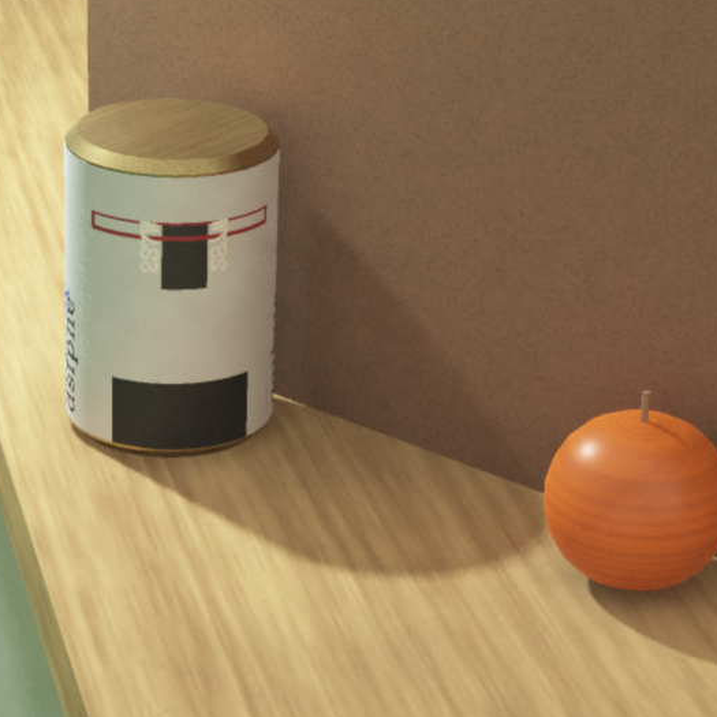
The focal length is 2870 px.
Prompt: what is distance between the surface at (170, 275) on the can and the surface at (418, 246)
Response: 8.7 centimeters

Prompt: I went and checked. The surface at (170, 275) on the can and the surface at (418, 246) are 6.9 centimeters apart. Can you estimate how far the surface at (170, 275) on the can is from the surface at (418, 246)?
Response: 6.9 centimeters

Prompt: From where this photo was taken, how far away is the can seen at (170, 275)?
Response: 76.9 centimeters

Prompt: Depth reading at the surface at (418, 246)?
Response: 78.4 centimeters

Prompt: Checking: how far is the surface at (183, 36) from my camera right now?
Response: 81.8 centimeters

